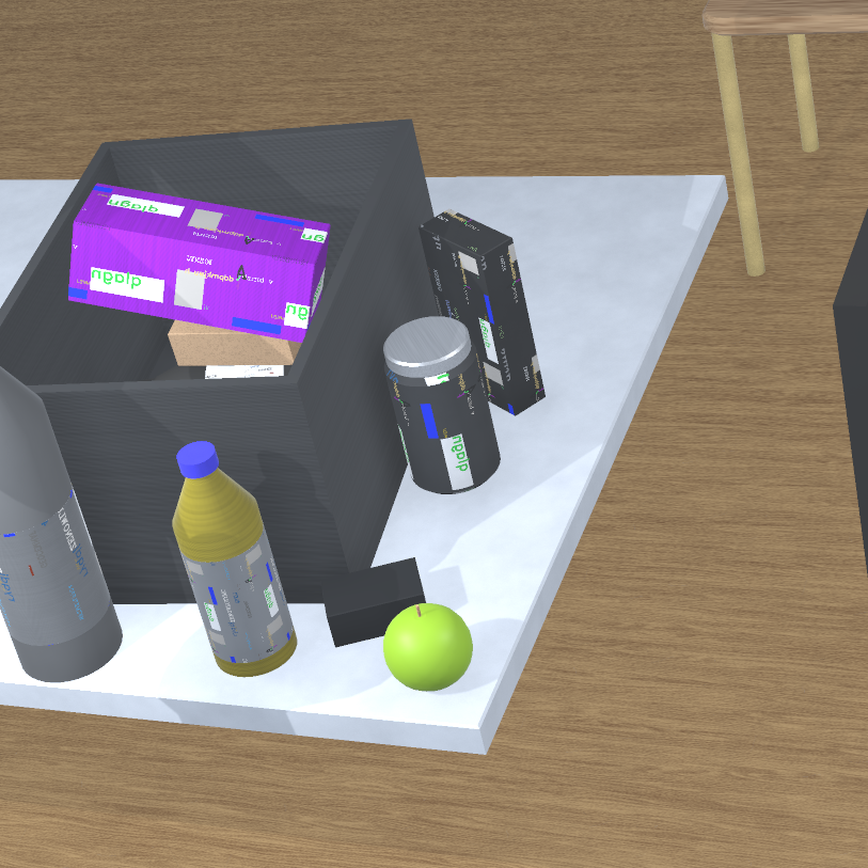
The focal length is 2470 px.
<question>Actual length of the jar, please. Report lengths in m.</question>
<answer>0.15 meters.</answer>
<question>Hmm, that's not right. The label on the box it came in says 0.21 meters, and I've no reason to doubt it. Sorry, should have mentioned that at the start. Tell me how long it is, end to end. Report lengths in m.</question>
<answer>0.21 meters.</answer>
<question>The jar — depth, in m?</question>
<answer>2.84 meters.</answer>
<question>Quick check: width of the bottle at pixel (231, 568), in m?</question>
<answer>0.09 meters.</answer>
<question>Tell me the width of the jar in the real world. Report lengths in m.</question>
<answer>0.11 meters.</answer>
